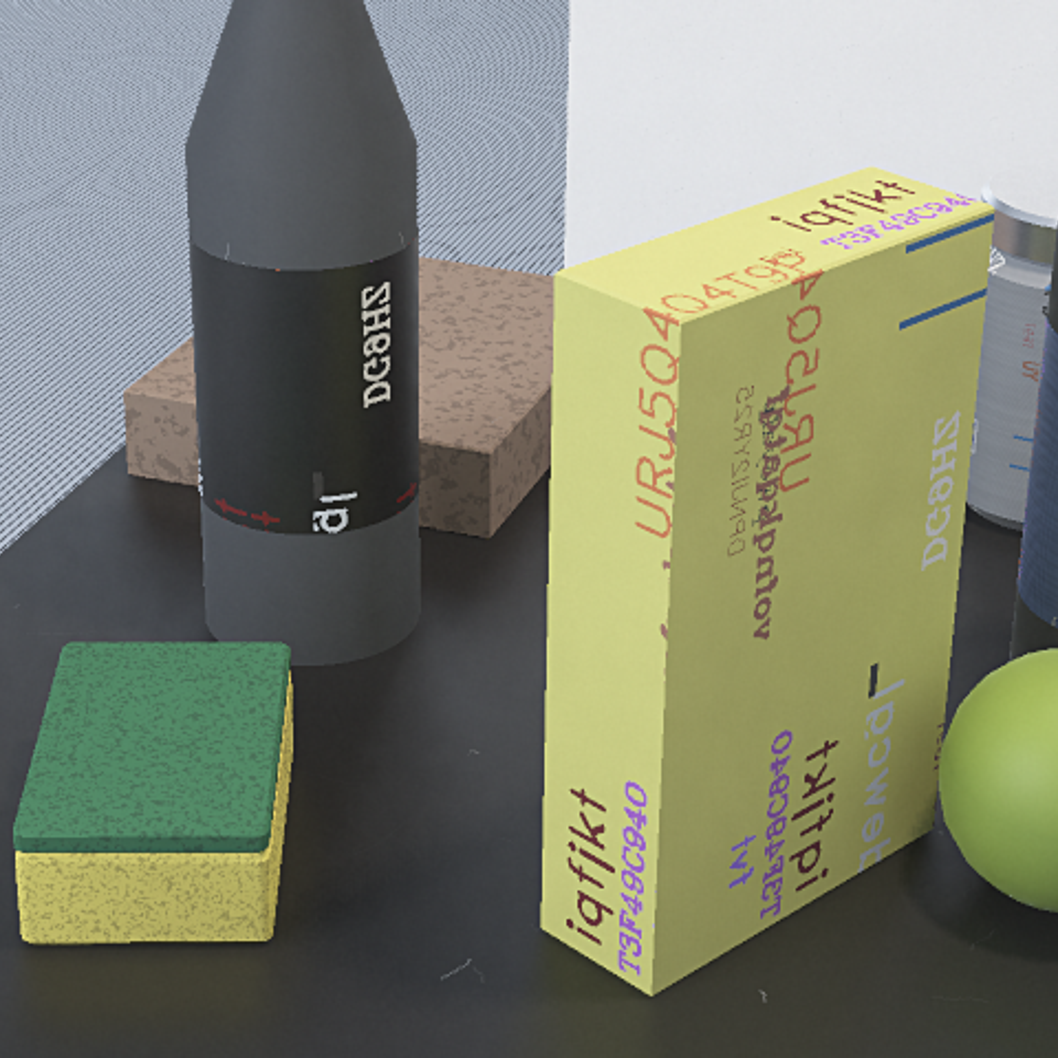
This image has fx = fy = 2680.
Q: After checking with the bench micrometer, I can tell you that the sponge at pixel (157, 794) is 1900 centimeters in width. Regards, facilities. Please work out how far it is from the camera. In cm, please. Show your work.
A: 1900 centimeters can't be right, so I'll go by the picture.
Real size ≈ 6.2 cm
Endpoints: (23, 792), (287, 792)
Size in the image = 287 - 23 = 264 px
Depth = focal length · real size / size in the image = 2680 · 6.2 / 264 = 62.9 cm
